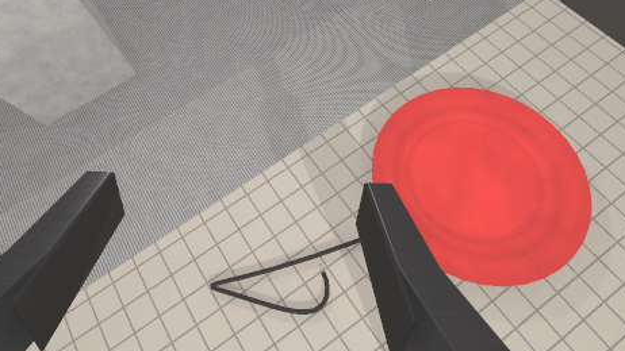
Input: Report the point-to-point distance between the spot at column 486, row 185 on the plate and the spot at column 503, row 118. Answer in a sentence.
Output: Taking depth into account, the spot at column 486, row 185 on the plate and the spot at column 503, row 118 are 3.6 inches apart.
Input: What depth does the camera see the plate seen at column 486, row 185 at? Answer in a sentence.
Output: The camera sees the plate seen at column 486, row 185 at a depth of 16.4 inches.
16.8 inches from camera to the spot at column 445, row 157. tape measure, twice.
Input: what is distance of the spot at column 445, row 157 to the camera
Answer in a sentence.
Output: In camera coordinates, the spot at column 445, row 157 has a depth of 16.8 inches.
